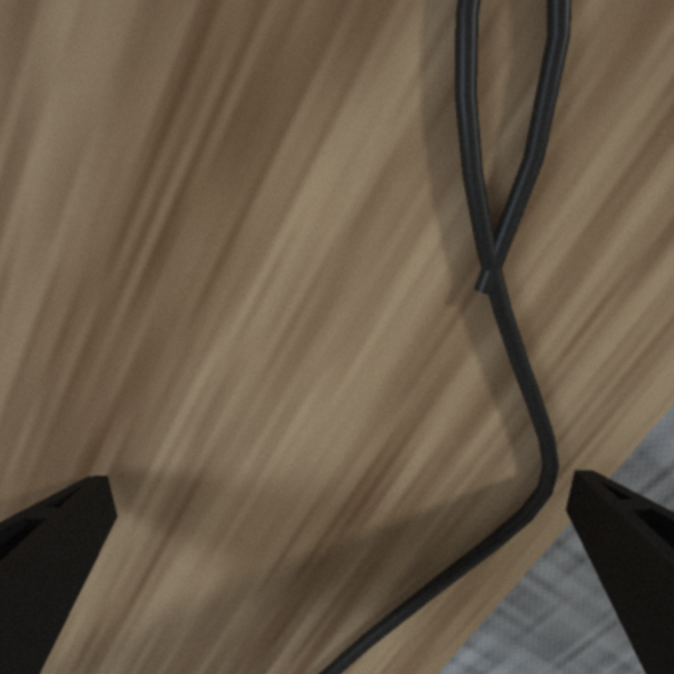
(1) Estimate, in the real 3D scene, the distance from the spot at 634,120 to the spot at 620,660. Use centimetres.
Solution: 15 cm.
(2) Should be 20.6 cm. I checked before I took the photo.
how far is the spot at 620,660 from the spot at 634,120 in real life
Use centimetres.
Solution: 20.6 cm.
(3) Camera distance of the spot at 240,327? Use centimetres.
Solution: 13.1 cm.
